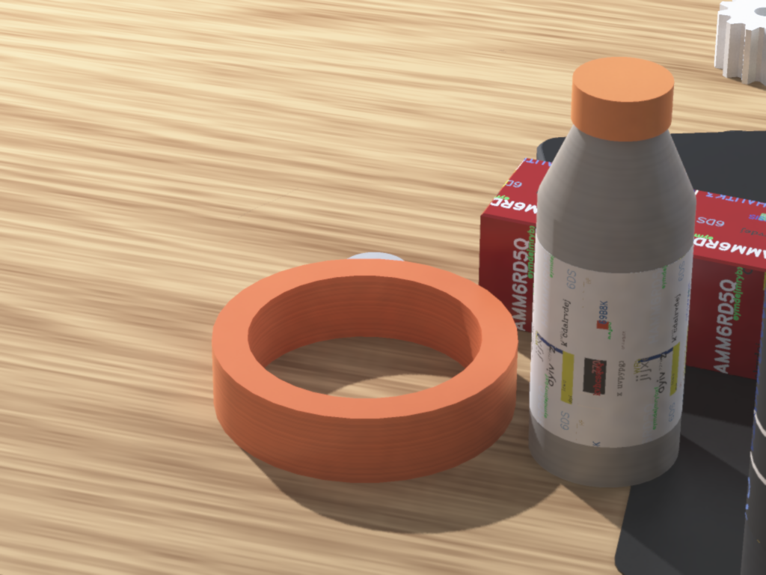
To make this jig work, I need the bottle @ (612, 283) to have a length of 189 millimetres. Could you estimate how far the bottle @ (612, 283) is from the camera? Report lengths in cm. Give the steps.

Physical size ≈ 13.5 cm
Edge pixels: (603, 487), (623, 57)
Size in pixels = √((623 - 603)² + (487 - 57)²) = 430 px
Focal length ≈ 2780 px
Depth = focal length · physical size / size in pixels = 2780 · 13.5 / 430 = 87.3 cm
